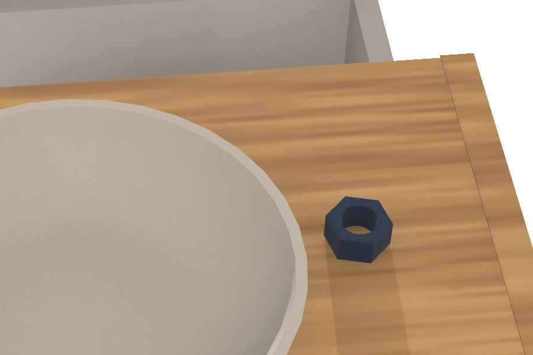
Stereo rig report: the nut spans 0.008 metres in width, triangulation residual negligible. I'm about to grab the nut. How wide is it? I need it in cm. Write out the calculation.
True span ≈ 0.8 cm, as given
Answer: 0.8 cm
